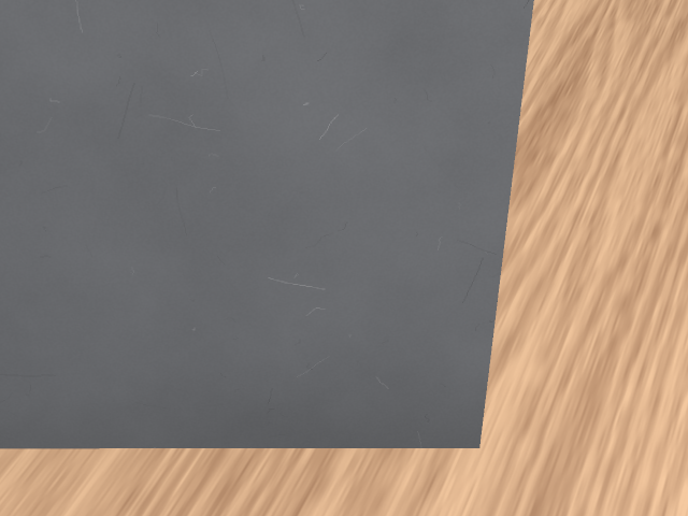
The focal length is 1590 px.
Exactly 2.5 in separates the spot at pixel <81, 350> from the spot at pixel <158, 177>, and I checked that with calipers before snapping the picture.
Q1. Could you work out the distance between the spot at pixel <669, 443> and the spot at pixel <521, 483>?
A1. 2.1 in

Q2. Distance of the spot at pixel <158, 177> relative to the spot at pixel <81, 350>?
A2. 2.5 in

